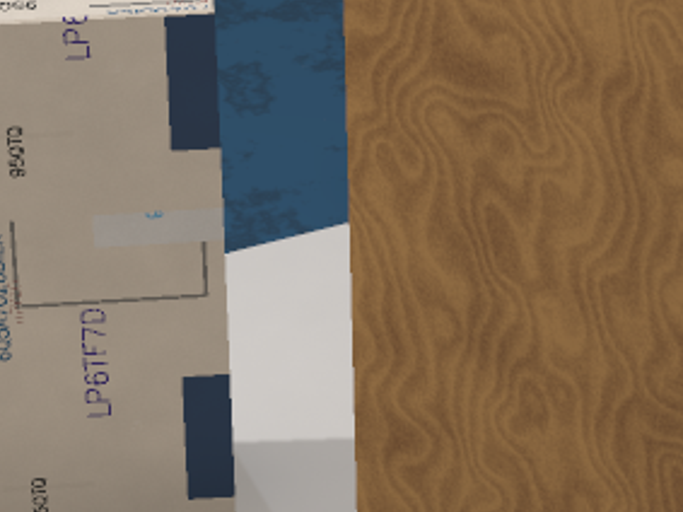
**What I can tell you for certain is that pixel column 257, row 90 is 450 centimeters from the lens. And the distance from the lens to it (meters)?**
4.5

